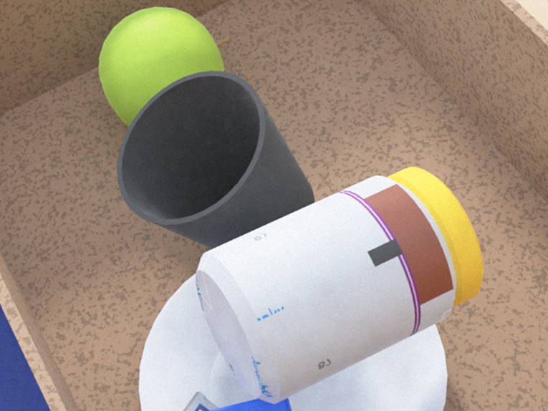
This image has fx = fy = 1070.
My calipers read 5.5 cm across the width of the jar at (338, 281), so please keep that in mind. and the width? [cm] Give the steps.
Real span ≈ 5.5 cm (from the question)
So the width is 5.5 cm.
